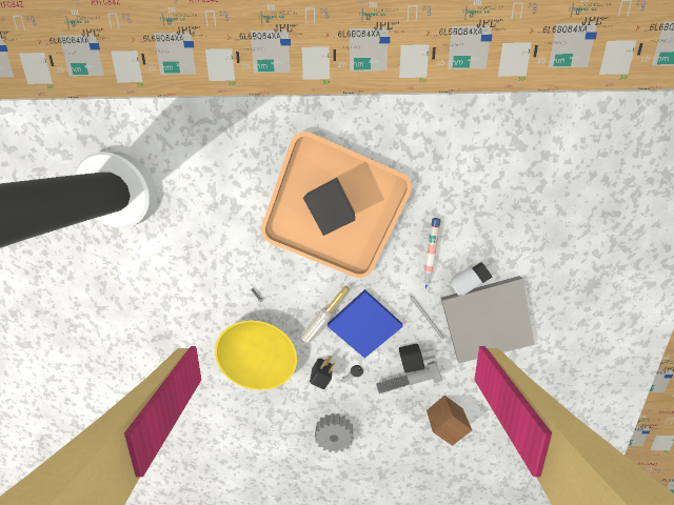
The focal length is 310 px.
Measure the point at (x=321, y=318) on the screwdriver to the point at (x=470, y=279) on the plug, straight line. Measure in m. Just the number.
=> 0.196
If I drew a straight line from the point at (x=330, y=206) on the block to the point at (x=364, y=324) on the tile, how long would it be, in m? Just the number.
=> 0.177
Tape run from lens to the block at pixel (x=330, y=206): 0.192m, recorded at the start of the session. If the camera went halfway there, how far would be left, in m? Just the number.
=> 0.096
